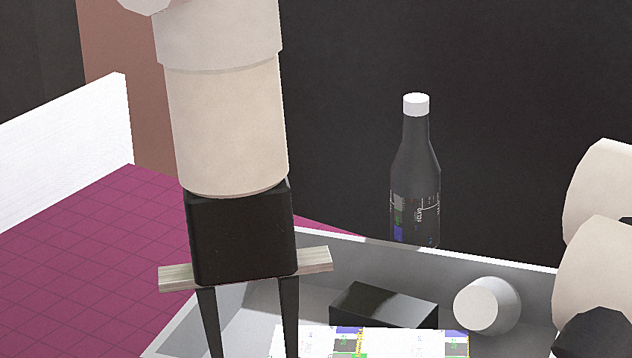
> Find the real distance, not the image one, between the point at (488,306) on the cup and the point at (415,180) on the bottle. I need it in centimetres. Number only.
20.7
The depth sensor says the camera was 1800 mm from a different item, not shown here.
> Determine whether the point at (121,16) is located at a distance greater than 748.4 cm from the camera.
No
